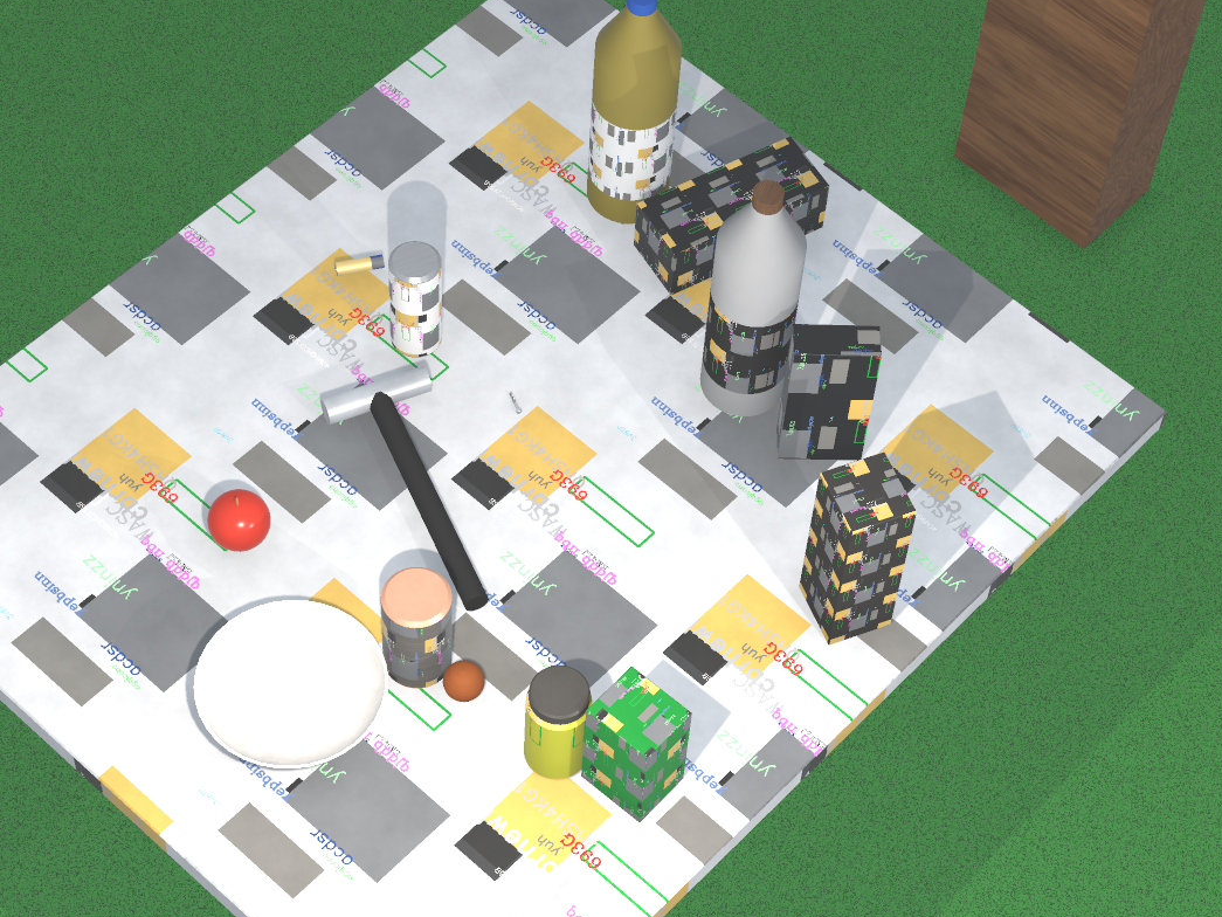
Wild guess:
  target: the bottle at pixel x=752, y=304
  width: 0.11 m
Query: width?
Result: 0.09 m, roughly.
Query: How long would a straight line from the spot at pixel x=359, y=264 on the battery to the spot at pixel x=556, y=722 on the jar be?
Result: Close to 0.63 m.
